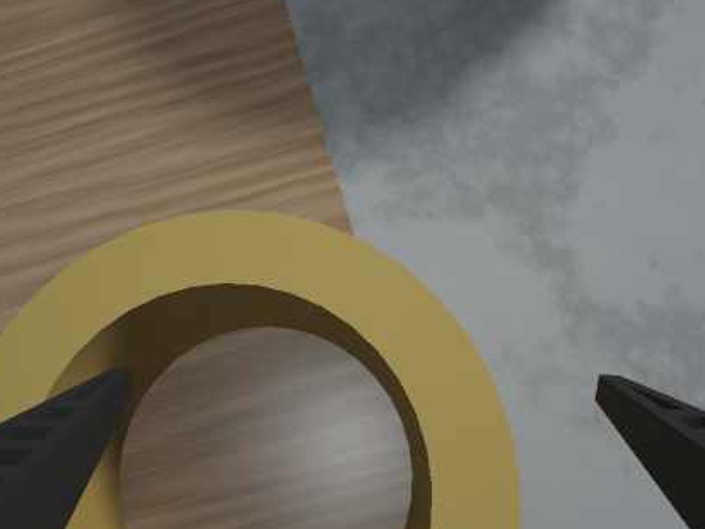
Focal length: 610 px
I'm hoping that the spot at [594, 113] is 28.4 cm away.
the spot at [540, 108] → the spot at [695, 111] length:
4.2 cm
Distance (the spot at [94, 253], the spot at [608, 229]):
13.1 cm
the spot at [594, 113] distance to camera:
18.2 cm
